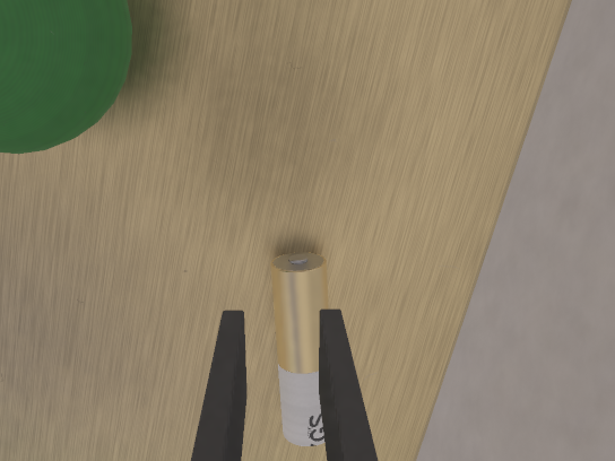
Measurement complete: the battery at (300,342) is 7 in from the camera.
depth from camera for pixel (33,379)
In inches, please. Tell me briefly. The camera sees pixel (33,379) at a depth of 7.7 in.
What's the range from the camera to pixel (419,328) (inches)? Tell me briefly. The camera depth at pixel (419,328) is 7.8 in.
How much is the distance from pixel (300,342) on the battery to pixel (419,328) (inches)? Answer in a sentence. The distance from pixel (300,342) on the battery to pixel (419,328) is 1.7 in.
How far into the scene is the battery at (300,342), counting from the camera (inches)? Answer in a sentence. The range from the camera to the battery at (300,342) is 7 in.
